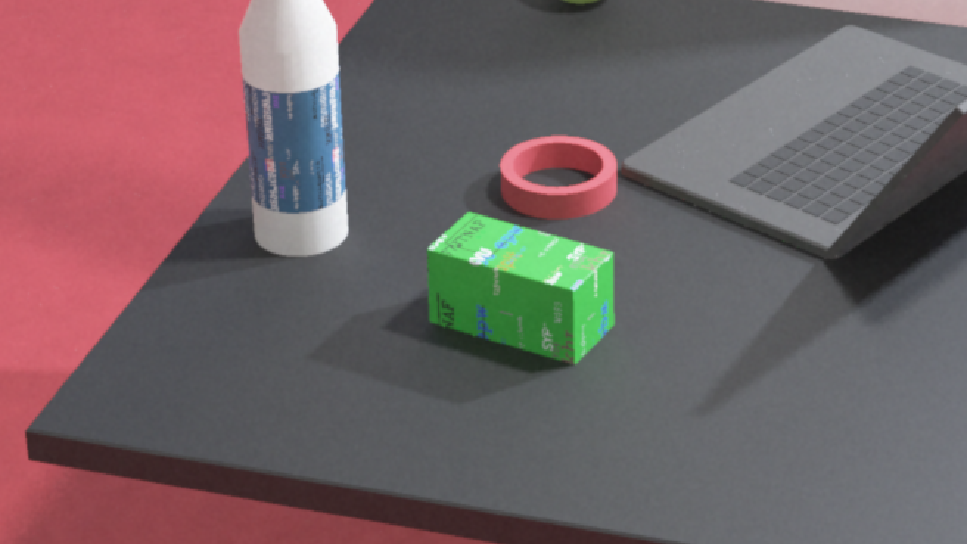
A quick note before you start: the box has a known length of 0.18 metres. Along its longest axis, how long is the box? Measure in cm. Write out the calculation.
Actual size ≈ 18.0 cm (as stated)
So the length is 18.0 cm.
